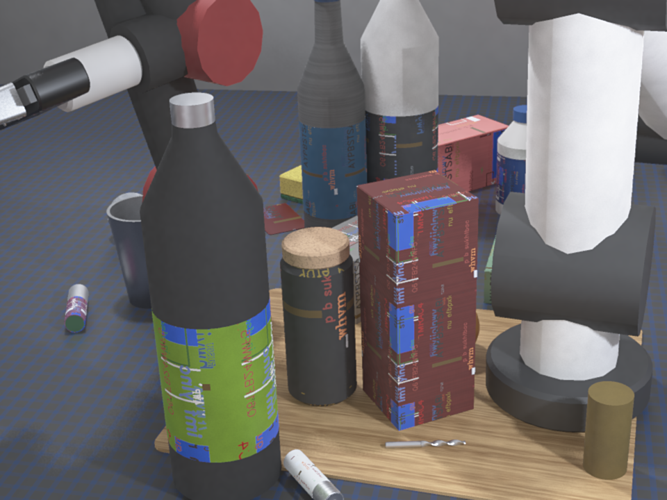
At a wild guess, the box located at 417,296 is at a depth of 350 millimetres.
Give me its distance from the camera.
851 millimetres
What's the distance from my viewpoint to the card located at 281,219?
1324 millimetres
